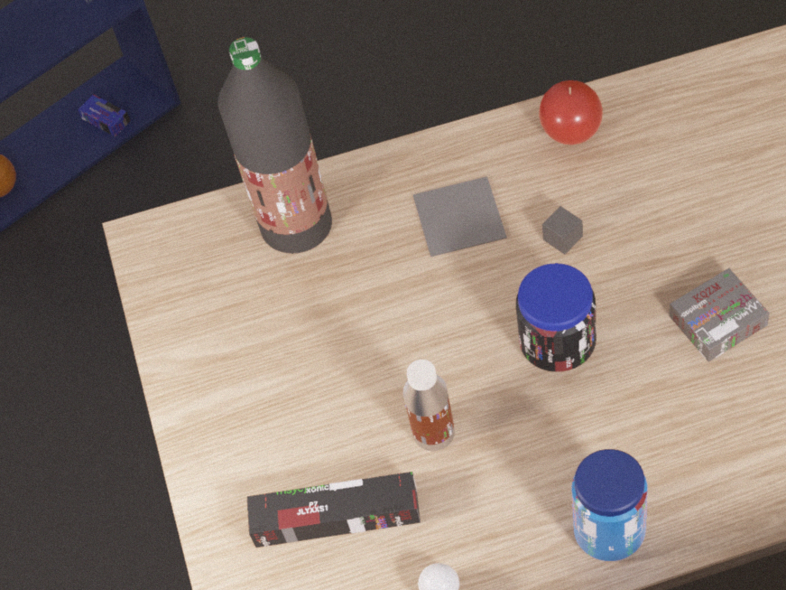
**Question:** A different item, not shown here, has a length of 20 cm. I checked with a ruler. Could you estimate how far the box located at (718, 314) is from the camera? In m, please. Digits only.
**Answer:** 1.8

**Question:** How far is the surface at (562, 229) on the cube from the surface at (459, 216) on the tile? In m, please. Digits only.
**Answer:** 0.14

